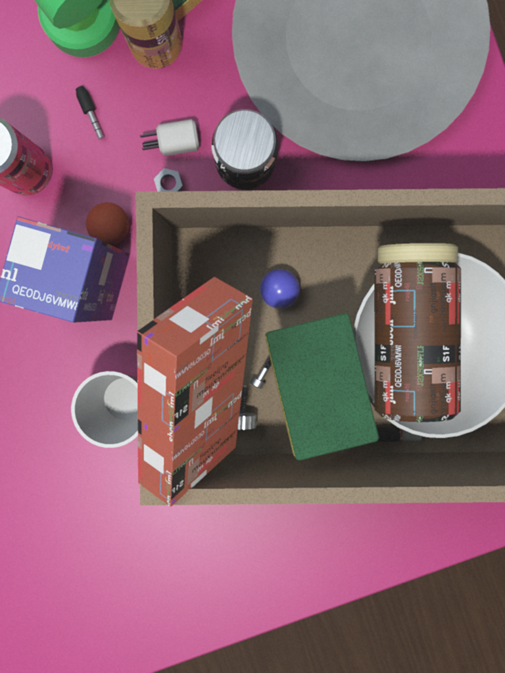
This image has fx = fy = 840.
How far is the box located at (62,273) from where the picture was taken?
~67.2 cm
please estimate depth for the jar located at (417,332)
~68.4 cm
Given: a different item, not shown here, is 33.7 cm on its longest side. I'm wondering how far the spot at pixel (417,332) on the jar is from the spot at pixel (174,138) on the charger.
~32 cm
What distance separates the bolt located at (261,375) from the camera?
~84.8 cm
